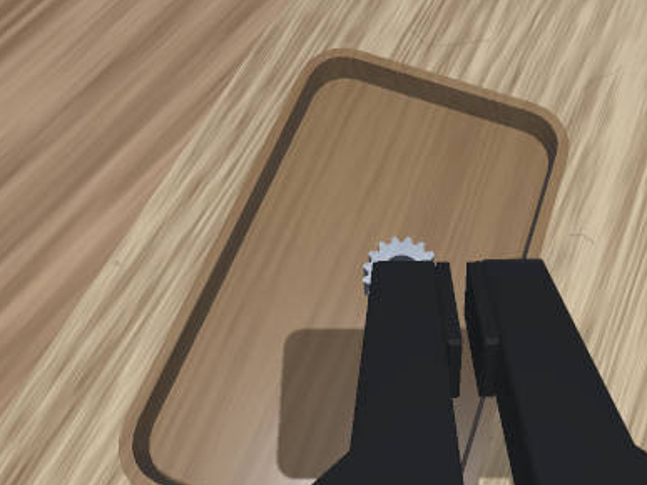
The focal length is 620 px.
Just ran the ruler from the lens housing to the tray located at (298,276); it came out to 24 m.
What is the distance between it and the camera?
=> That 24 m doesn't fit this picture. I'd estimate 24 cm.
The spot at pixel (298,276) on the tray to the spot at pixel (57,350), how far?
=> Approx. 9.2 cm
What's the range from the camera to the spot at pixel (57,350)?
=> Approx. 24.3 cm
